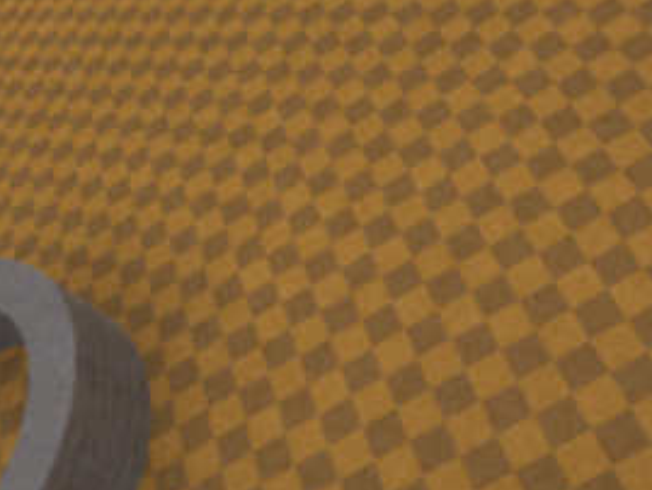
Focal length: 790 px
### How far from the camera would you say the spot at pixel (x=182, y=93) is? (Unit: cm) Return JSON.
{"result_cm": 25.8}

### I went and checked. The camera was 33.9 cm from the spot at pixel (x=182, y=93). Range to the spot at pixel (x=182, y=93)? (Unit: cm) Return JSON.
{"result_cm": 33.9}

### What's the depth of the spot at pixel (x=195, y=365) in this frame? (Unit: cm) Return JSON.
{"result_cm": 25.4}

